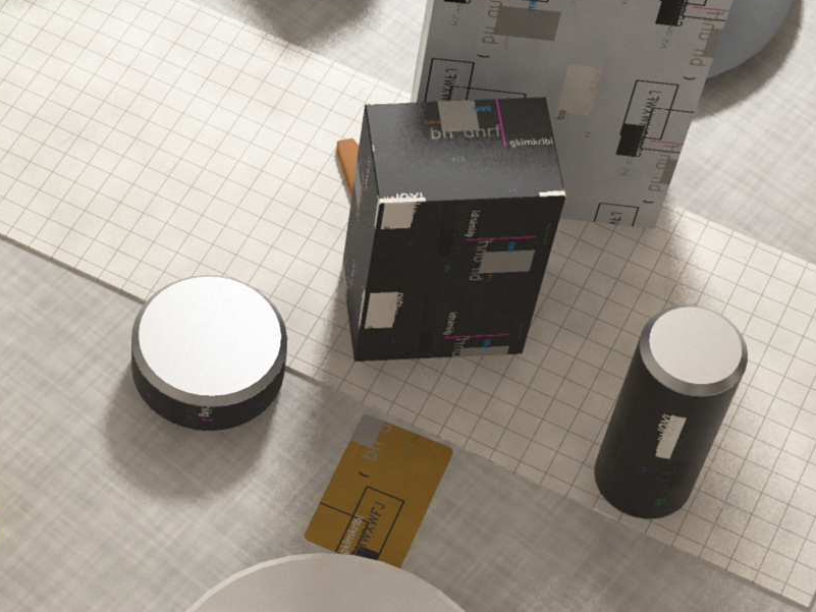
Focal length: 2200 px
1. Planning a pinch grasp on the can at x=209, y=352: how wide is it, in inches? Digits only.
3
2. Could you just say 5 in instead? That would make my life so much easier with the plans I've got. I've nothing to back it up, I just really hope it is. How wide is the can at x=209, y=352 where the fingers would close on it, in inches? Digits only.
3
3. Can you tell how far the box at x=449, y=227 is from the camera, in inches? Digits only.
44
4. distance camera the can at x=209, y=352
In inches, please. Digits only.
47
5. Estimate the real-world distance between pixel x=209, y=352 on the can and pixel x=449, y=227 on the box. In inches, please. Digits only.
6
